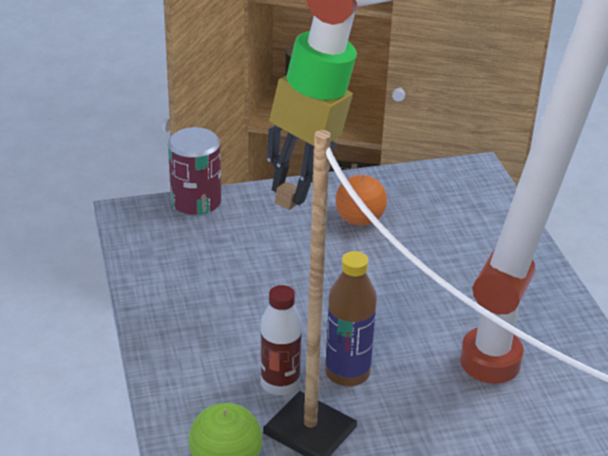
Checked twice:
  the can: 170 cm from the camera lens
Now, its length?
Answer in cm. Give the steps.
Distance from the camera ≈ 170.0 cm, as given
Opposite edges: (193, 127), (196, 215)
Span in pixels = √((196 − 193)² + (215 − 127)²) = 88 px
Focal length ≈ 1170 px
Actual span = distance from the camera × span in pixels ÷ focal length = 170.0 × 88 ÷ 1170 = 12.8 cm
